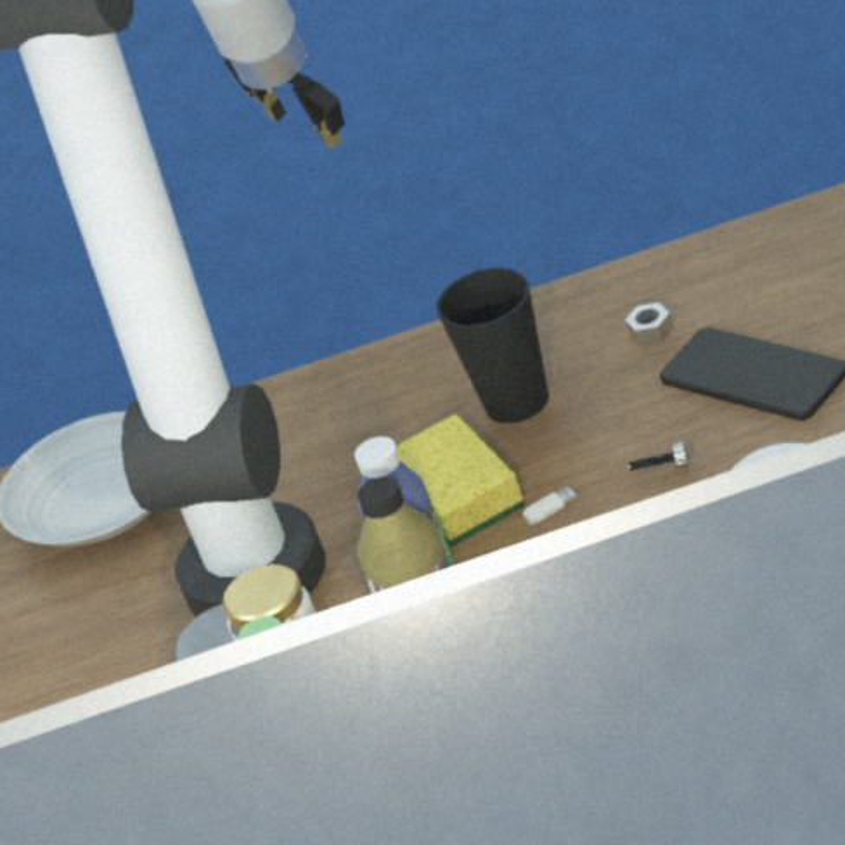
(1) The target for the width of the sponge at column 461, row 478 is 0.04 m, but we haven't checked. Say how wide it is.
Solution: 0.06 m
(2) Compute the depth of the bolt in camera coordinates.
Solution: 2.2 m
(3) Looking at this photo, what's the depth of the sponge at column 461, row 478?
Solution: 2.2 m
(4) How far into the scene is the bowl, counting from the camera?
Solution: 2.35 m
